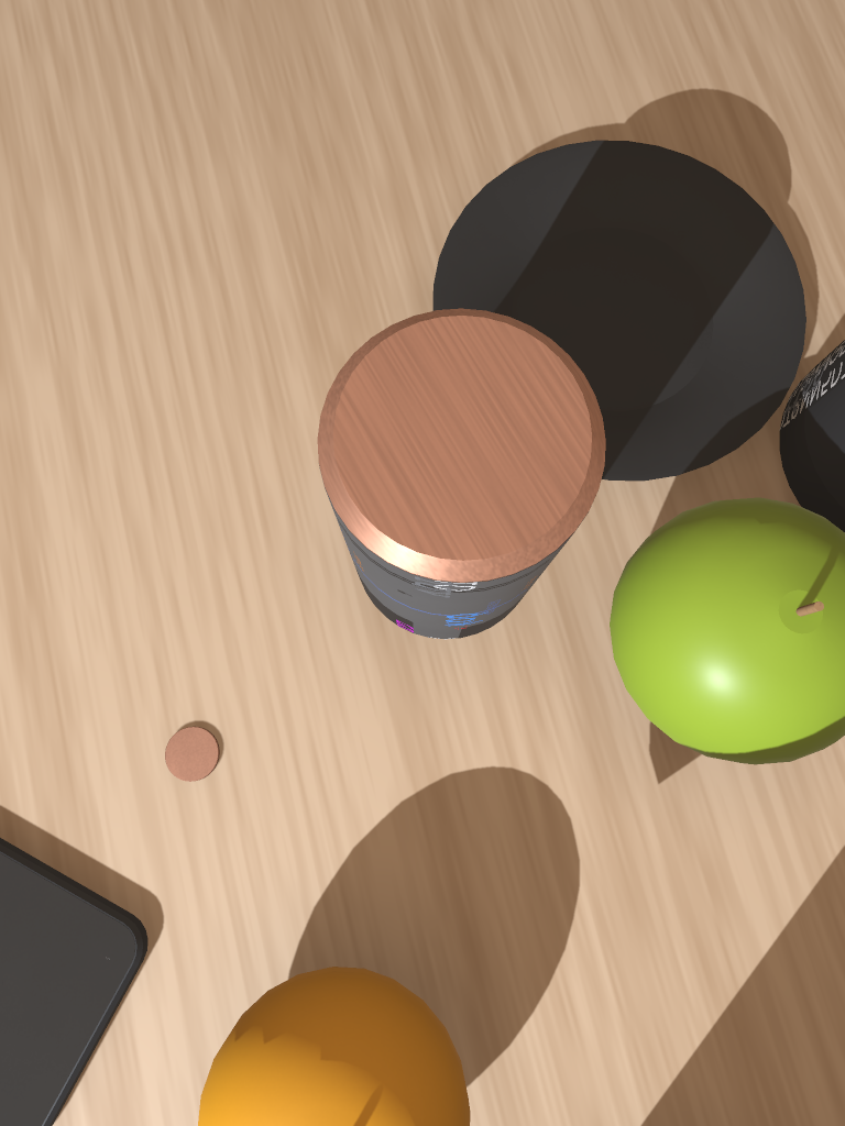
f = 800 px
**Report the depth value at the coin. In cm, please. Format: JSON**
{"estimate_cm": 28.2}

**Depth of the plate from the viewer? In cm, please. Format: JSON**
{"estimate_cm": 31.7}

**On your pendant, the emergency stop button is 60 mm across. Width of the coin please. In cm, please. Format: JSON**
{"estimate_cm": 1.9}

